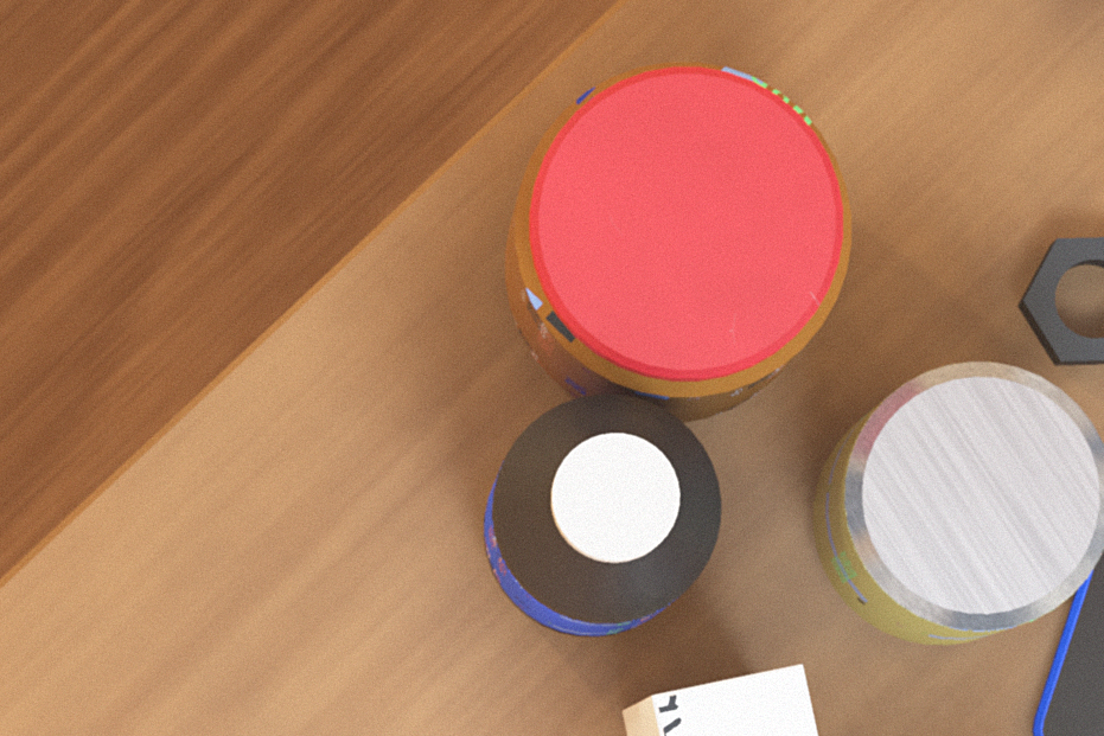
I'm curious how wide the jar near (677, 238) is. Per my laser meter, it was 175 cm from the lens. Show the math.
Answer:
Distance ≈ 175.0 cm, as given
Endpoints: (516, 201), (843, 277)
Size in the image = sqrt((843 - 516)^2 + (277 - 201)^2) = 336 px
Focal length ≈ 6860 px
Physical size = distance * size in the image / focal length = 175.0 * 336 / 6860 = 8.6 cm
